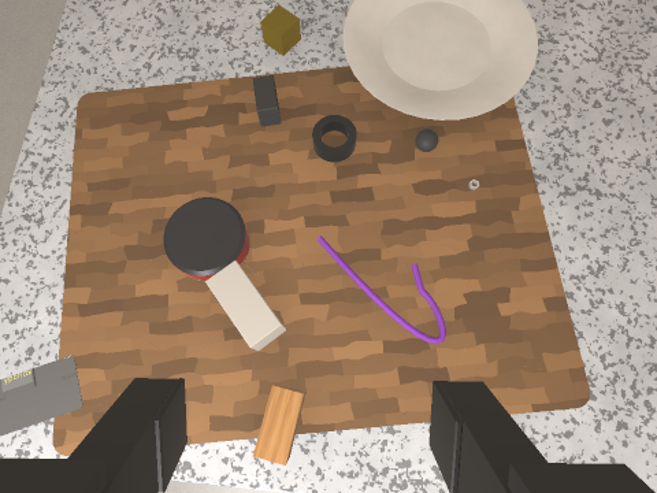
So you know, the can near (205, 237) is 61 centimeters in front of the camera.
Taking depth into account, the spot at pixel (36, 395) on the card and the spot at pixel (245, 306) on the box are 32.7 centimeters apart.
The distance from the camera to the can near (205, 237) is 61 centimeters.
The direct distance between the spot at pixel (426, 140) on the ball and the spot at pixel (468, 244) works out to 16.9 centimeters.
